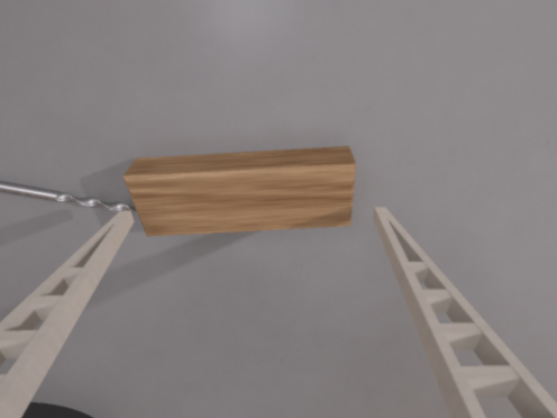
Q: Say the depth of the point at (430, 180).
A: Roughly 13.8 centimeters from the viewpoint.
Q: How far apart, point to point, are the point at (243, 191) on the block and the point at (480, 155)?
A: 9.7 centimeters
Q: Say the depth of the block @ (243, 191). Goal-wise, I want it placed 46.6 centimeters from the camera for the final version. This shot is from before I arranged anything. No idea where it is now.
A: Depth: 12.1 centimeters.
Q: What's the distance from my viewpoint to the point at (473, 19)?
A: It's about 10 centimeters away.
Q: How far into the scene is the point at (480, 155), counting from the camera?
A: Approximately 13.1 centimeters.
